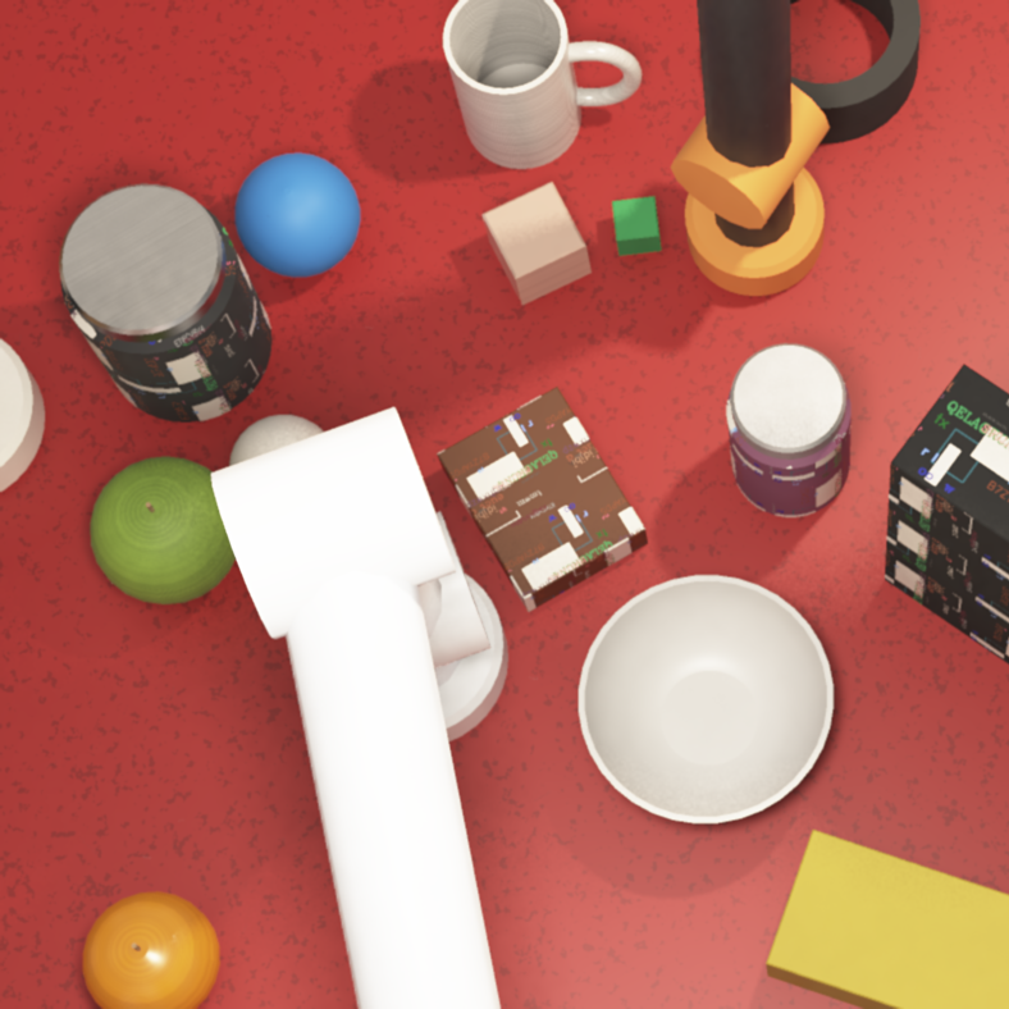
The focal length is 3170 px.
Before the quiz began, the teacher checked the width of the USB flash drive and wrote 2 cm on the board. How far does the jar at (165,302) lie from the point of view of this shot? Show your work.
Physical size ≈ 8.6 cm
Edges: (88, 341), (241, 265)
Size in pixels = √((241 - 88)² + (341 - 265)²) = 171 px
Distance = focal length · physical size / size in pixels = 3170 · 8.6 / 171 = 159.4 cm
